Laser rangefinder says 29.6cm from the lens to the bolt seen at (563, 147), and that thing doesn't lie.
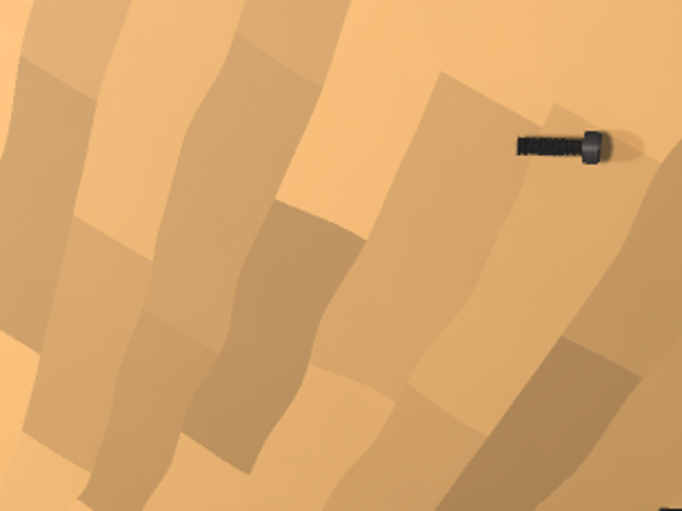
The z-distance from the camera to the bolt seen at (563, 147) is 29.6cm.
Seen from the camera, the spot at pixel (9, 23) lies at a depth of 36.4cm.
